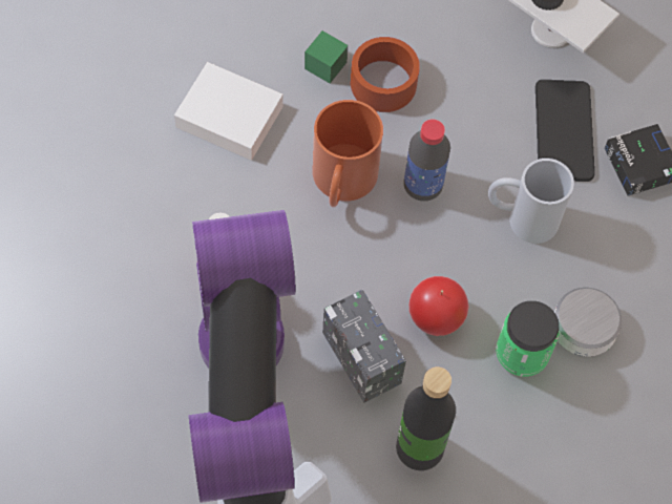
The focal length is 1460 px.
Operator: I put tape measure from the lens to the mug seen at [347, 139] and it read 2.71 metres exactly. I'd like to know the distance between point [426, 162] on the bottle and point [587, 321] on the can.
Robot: 0.39 metres.
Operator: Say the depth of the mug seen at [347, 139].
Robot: 2.71 metres.
